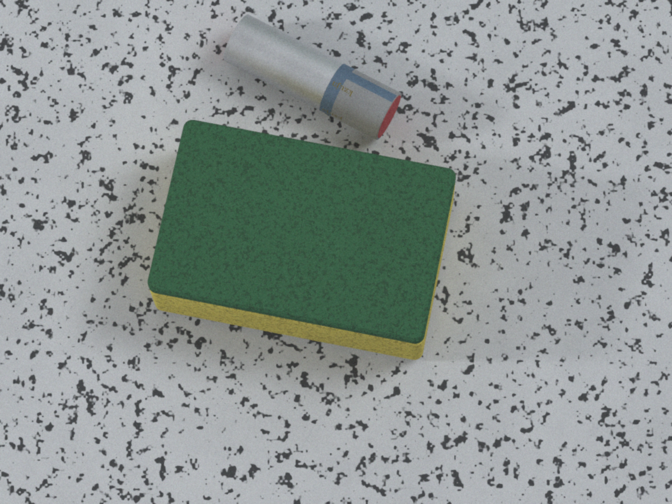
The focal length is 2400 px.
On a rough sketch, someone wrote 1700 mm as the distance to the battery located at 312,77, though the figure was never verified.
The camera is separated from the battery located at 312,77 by 946 mm.
